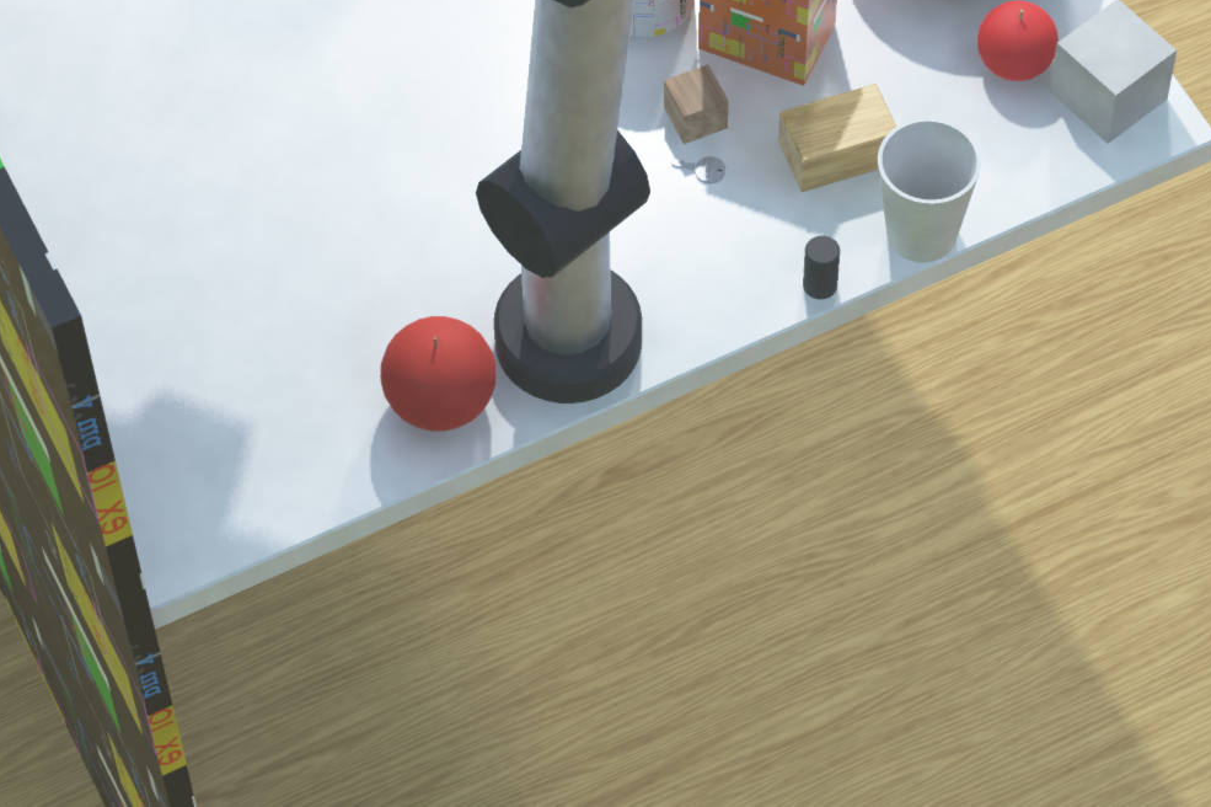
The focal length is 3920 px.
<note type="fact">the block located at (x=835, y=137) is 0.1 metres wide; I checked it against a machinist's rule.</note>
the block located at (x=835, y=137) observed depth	3.45 metres
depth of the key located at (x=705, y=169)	3.49 metres
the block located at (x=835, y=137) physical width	0.1 metres
